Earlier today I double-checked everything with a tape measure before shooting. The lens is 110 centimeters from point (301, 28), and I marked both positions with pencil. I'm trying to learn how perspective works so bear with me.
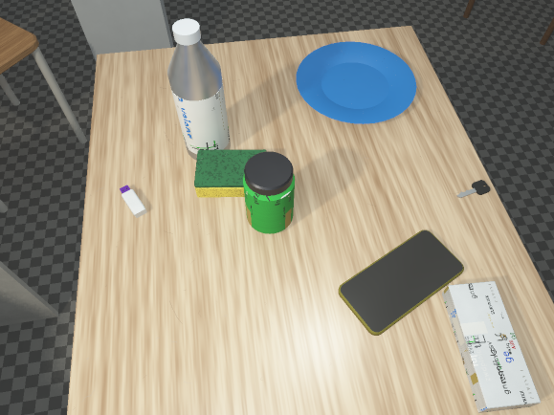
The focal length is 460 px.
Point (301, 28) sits 110 centimeters from the camera.
